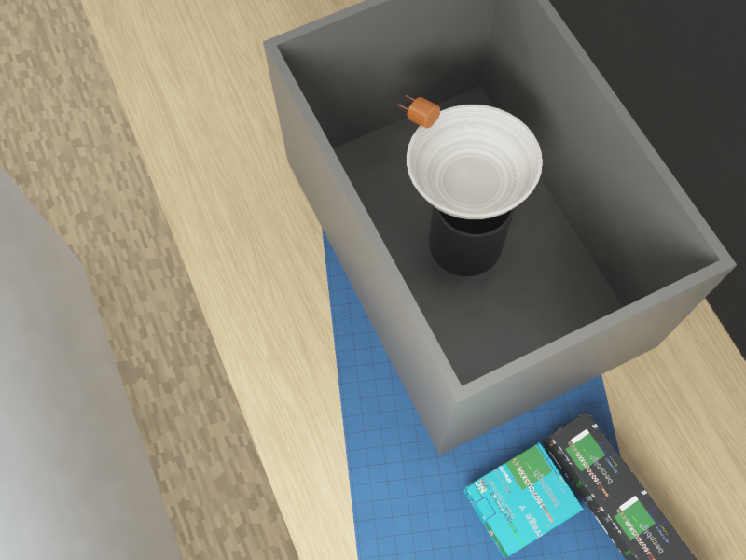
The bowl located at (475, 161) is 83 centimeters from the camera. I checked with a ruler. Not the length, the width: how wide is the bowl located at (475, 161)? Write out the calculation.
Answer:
Depth = 83.0 cm, as given
Endpoints: (424, 198), (524, 125)
Apparent size = sqrt((524 - 424)^2 + (198 - 125)^2) = 124 px
Focal length ≈ 850 px
Actual size = depth * apparent size / focal length = 83.0 * 124 / 850 = 12.1 cm
